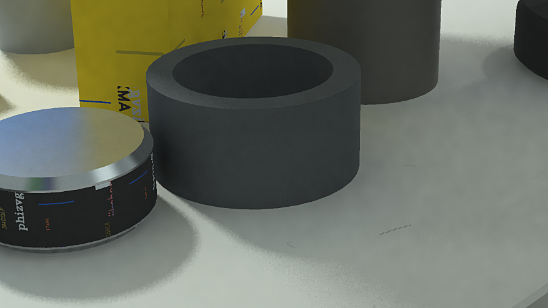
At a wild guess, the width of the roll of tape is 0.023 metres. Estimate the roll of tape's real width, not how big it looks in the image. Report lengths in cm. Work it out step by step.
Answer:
Distance from the camera ≈ 46.9 cm
Edge pixels: (149, 122), (359, 122)
Size in pixels = 359 - 149 = 210 px
Focal length ≈ 1020 px
True size = distance from the camera * size in pixels / focal length = 46.9 * 210 / 1020 = 9.7 cm
